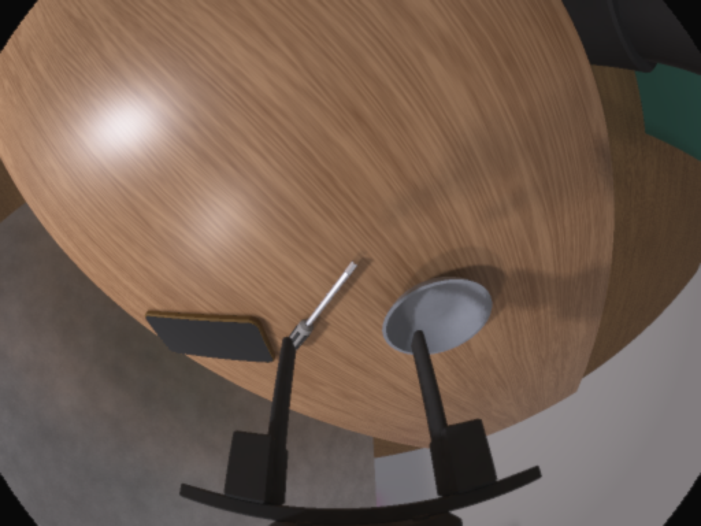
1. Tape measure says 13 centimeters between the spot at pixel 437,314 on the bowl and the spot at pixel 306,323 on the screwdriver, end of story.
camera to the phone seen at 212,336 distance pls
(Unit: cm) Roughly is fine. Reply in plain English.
That's 25 centimeters.
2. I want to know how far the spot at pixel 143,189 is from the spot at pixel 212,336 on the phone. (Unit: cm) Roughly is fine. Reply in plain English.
I get 18 centimeters.
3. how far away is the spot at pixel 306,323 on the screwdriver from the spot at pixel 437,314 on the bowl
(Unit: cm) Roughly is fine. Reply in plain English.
Straight line: 13 centimeters.
